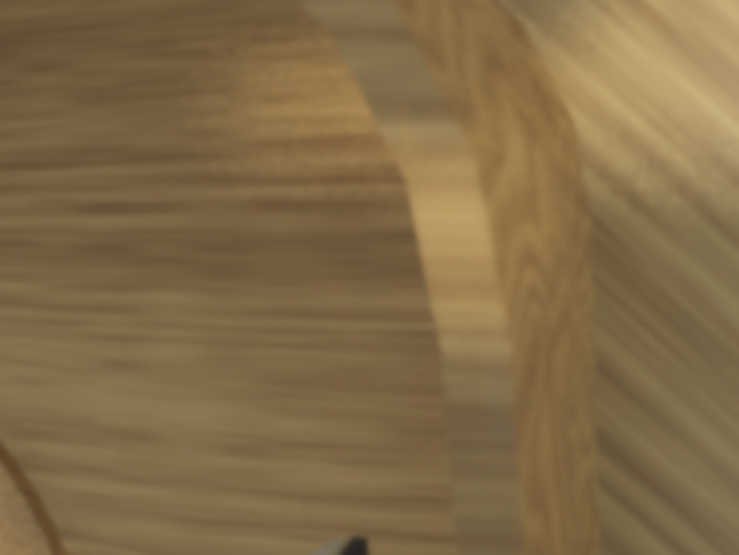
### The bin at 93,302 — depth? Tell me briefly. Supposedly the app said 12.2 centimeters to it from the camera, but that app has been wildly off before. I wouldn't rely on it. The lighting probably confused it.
Roughly 16.7 centimeters from the viewpoint.

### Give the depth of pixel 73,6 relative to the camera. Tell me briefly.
Roughly 15.8 centimeters from the viewpoint.

